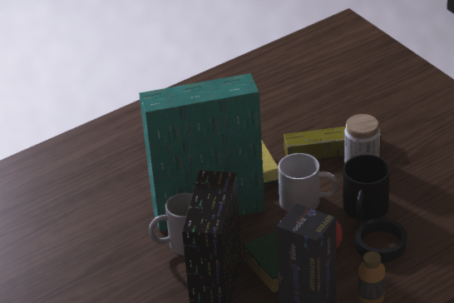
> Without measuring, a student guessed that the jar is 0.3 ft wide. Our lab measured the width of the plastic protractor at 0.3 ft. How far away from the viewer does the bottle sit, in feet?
It's 7.5 ft away.
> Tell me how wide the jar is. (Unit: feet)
Somewhere near 0.2 ft.
